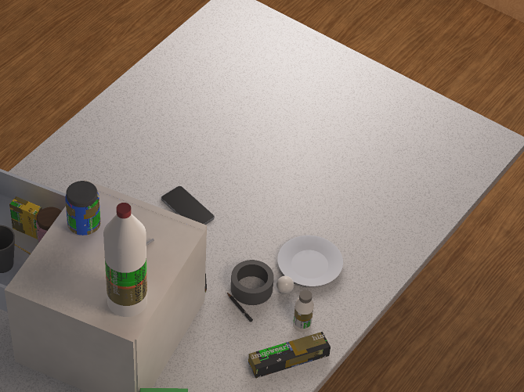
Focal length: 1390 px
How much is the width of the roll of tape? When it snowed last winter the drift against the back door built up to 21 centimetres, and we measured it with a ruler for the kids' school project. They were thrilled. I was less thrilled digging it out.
10 centimetres.
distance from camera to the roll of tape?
345 centimetres.
